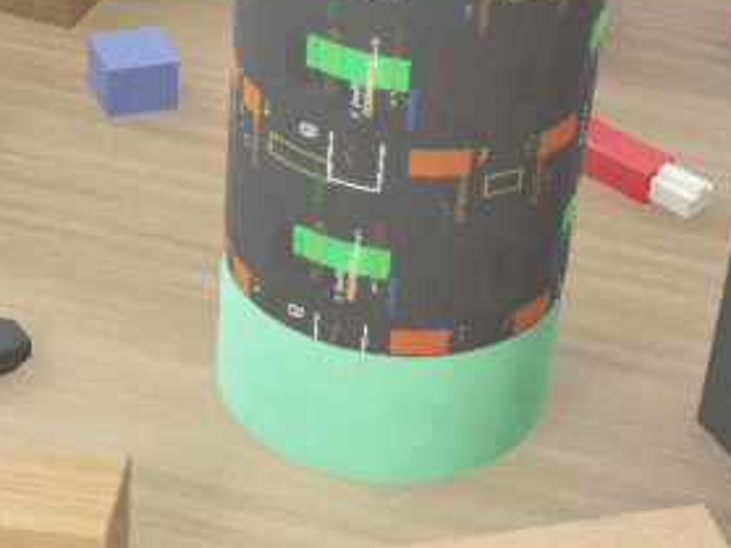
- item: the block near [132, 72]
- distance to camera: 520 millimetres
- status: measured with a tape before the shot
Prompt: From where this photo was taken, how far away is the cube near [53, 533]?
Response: Depth: 386 millimetres.

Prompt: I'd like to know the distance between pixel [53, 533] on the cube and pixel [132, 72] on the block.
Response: I get 159 millimetres.

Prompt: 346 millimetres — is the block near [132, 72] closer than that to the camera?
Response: nope

